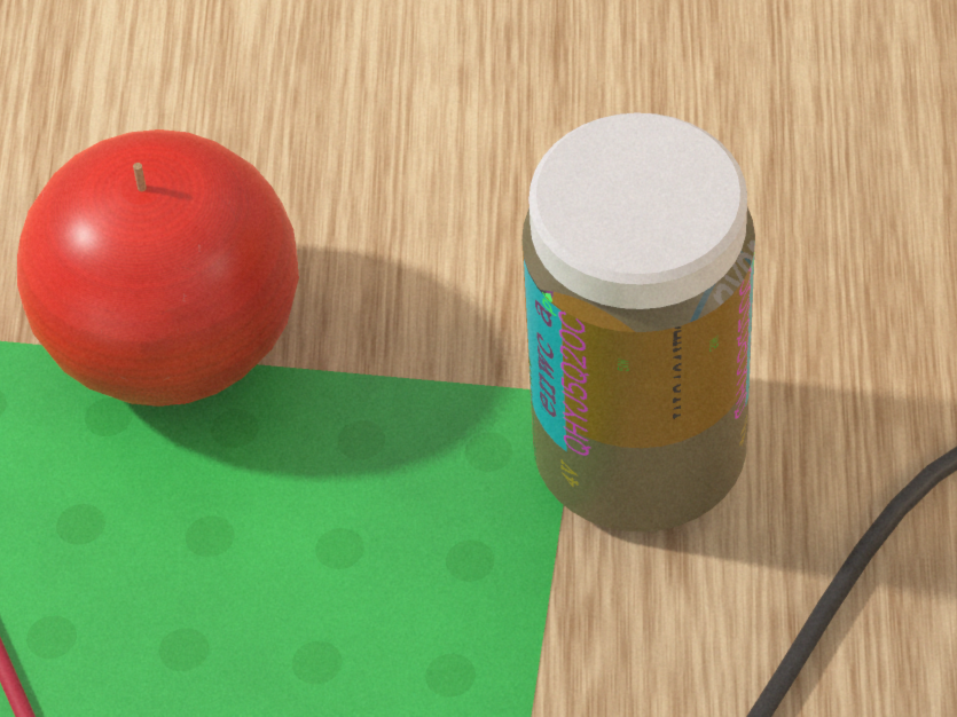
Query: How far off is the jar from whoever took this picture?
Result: 85.8 cm
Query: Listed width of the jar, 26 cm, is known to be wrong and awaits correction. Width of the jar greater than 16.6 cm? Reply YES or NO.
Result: NO
